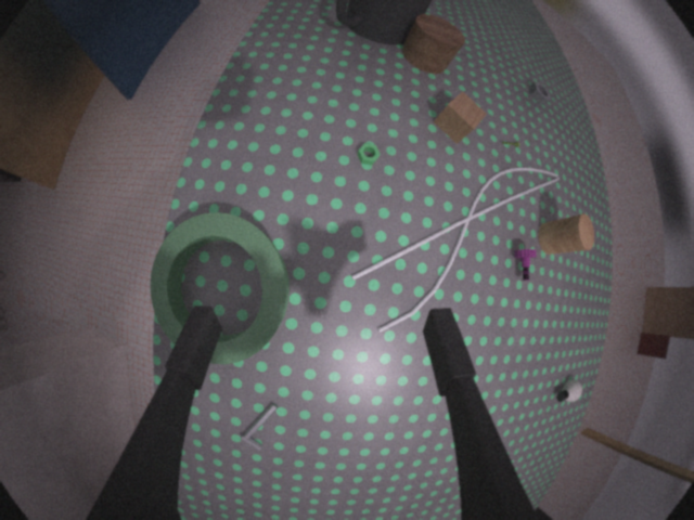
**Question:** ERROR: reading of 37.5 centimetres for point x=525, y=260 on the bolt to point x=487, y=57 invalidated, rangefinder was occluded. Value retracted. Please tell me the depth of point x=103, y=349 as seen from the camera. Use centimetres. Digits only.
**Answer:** 60.1

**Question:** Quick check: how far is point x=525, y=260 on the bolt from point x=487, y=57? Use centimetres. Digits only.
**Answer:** 29.6

